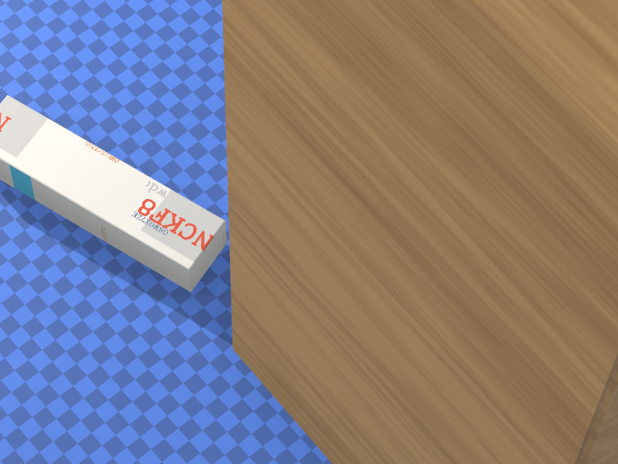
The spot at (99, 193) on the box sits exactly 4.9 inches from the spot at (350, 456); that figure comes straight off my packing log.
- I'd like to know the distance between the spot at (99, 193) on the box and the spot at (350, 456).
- 4.9 inches
